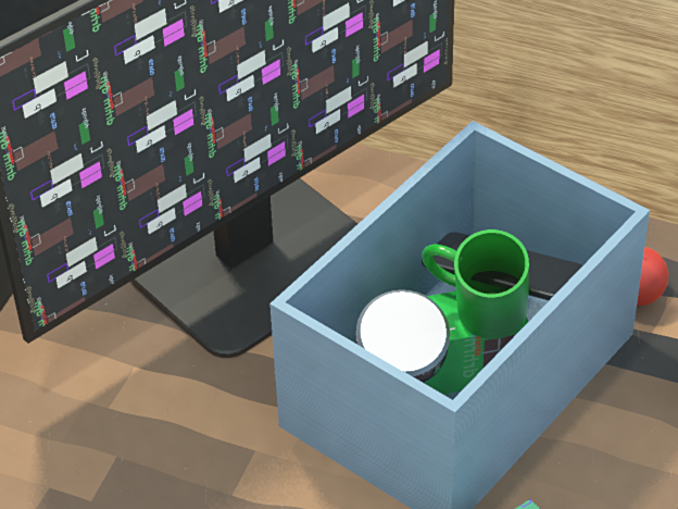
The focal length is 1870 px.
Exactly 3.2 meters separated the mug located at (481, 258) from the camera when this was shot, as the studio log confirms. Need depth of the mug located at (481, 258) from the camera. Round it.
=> 3.2 meters.
